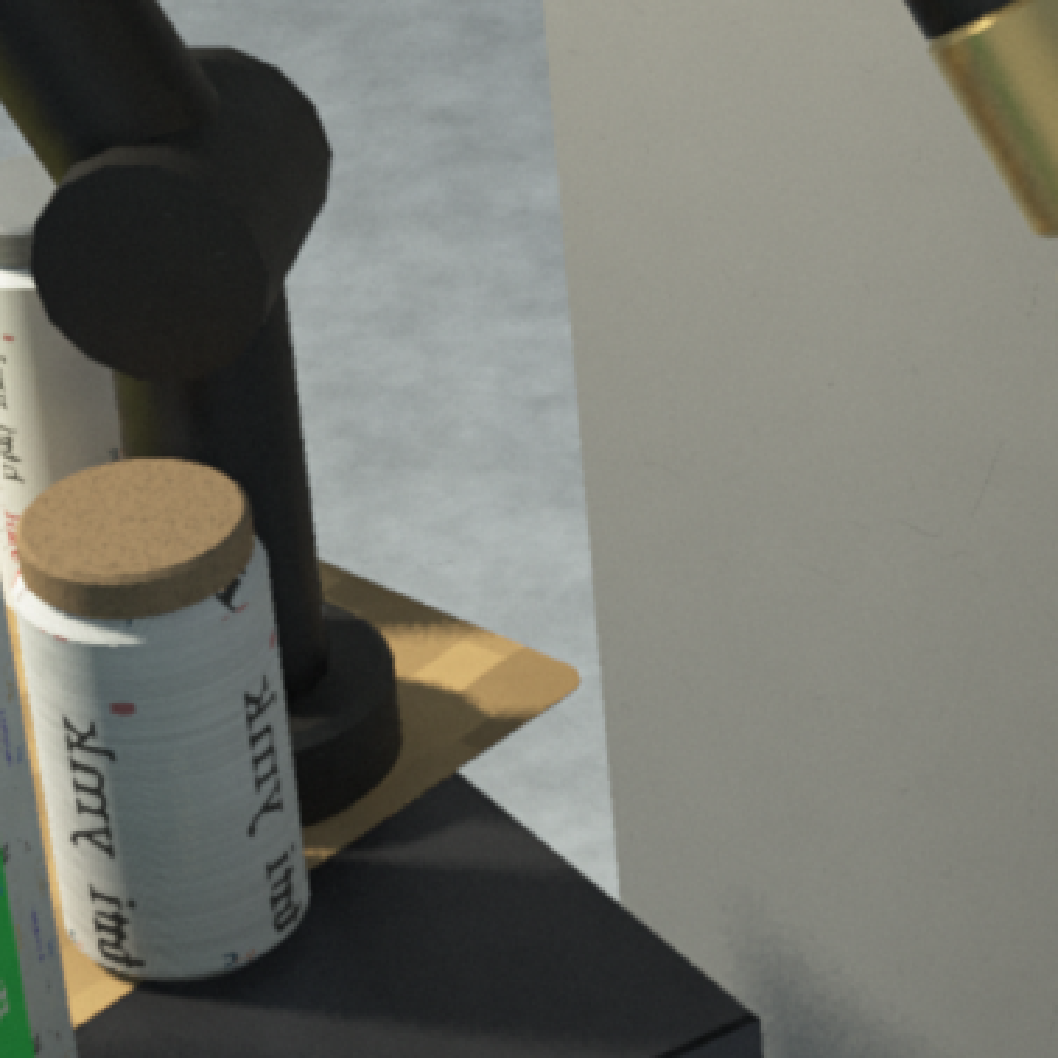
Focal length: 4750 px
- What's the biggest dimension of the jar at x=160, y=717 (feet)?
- 0.5 ft
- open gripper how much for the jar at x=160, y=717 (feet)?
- 0.2 ft
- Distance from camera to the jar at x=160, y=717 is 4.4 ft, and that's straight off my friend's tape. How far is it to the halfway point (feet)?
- 2.2 ft
